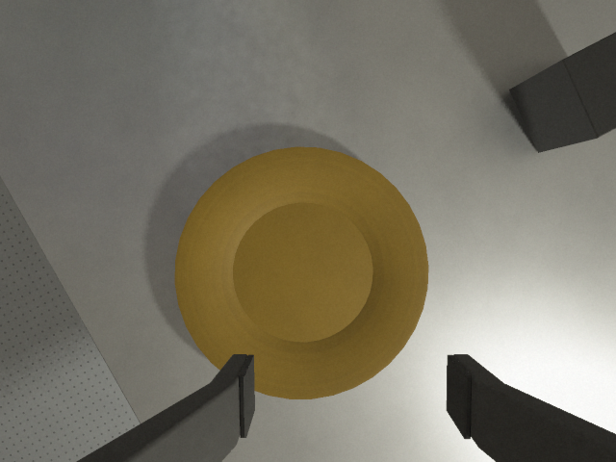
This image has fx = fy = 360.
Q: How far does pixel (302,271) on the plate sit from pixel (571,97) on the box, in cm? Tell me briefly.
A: Close to 24.5 cm.
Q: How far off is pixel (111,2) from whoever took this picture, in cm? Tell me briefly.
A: 30.2 cm.
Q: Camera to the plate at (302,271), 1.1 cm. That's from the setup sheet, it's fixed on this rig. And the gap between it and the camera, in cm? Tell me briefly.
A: I think there's been a mix-up: it looks like 31.7 cm, not 1.1 cm.
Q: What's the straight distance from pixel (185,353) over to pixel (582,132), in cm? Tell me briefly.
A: It comes to 36.6 cm.
